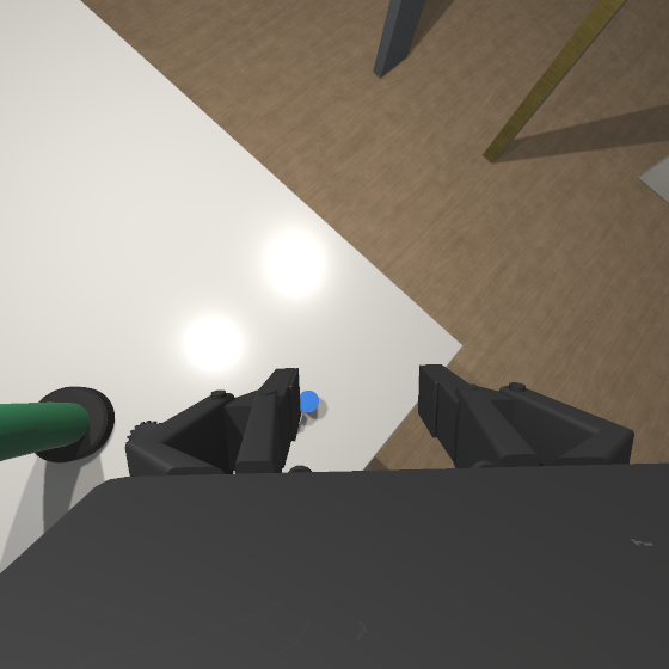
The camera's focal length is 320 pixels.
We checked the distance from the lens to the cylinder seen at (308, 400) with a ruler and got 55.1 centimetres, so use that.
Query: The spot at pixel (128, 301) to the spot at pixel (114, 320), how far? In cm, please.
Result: I get 4.2 centimetres.
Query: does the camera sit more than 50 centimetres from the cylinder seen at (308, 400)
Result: yes
